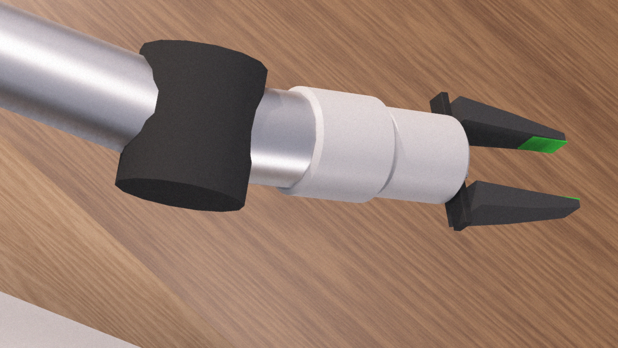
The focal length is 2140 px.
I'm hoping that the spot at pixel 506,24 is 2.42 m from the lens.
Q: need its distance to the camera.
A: The camera sees the spot at pixel 506,24 at a depth of 2.51 m.
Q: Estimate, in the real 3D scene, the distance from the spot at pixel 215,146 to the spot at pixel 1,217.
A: The Euclidean distance from the spot at pixel 215,146 to the spot at pixel 1,217 measures 0.48 m.
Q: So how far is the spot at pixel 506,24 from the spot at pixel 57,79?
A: The straight-line distance between the spot at pixel 506,24 and the spot at pixel 57,79 is 1.32 m.
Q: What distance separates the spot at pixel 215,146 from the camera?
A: In camera coordinates, the spot at pixel 215,146 has a depth of 1.25 m.
